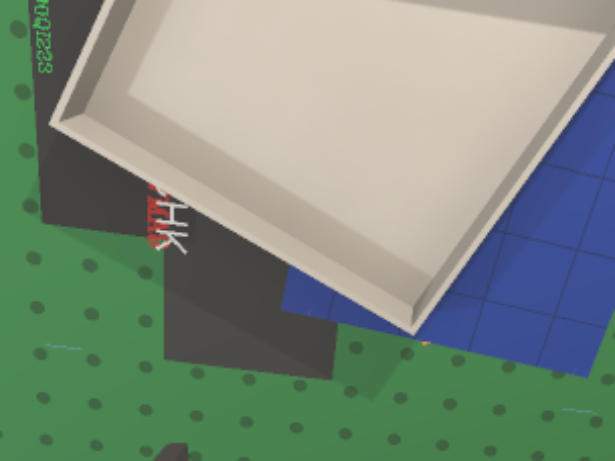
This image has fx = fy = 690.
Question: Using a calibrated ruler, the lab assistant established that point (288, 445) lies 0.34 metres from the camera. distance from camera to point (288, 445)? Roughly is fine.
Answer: 0.34 metres

